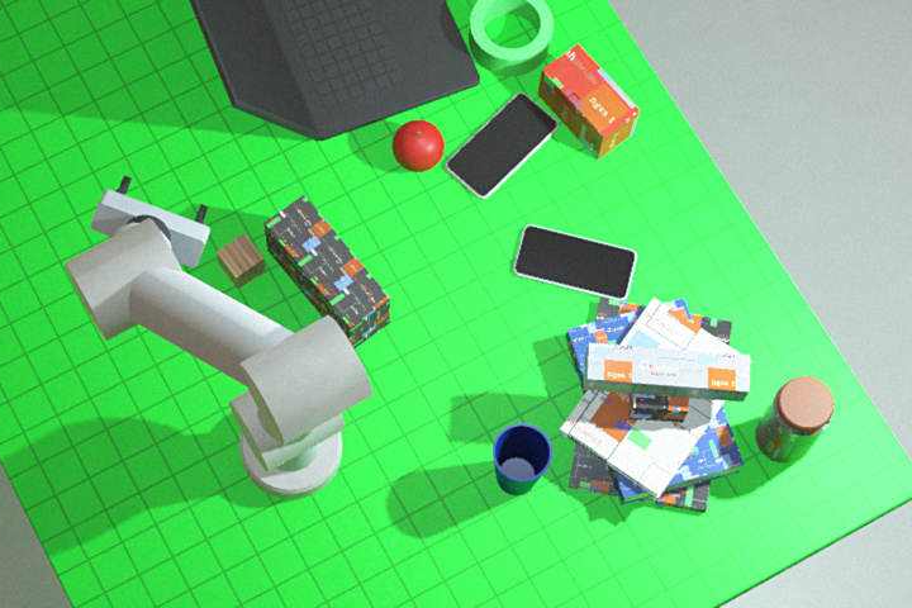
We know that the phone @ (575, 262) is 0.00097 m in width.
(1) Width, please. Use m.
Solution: It looks closer to 0.07 m, so I'd double-check that 0.00097 m.
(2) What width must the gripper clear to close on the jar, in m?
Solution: approx. 0.07 m
